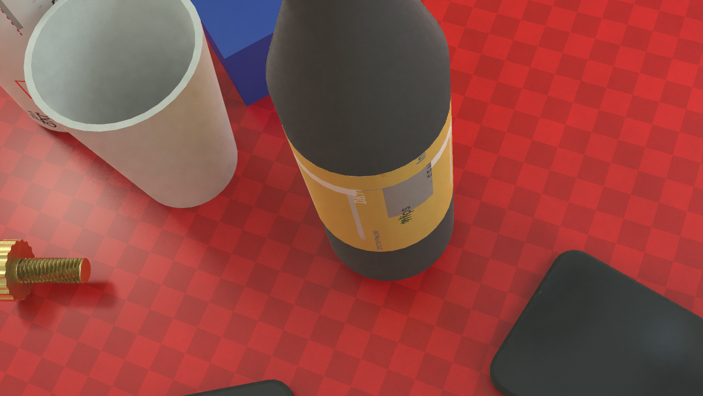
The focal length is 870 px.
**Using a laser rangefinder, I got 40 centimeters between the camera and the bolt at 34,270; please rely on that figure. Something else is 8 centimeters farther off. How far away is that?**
48 centimeters.

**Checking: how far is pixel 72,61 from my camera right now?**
About 37.1 centimeters.

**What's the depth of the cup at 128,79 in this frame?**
About 40.4 centimeters.

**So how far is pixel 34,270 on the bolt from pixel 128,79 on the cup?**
About 9.8 centimeters.

